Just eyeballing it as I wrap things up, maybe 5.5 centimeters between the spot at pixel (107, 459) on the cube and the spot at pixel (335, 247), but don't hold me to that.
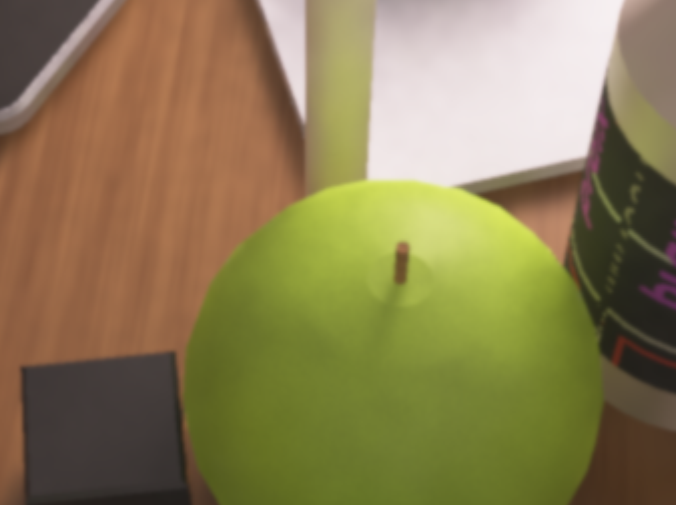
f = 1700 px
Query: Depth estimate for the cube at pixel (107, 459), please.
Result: 33.7 centimeters
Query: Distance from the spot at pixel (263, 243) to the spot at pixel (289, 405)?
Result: 3.7 centimeters
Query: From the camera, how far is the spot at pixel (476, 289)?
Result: 31.1 centimeters
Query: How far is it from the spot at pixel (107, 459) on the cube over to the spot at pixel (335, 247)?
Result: 6.6 centimeters
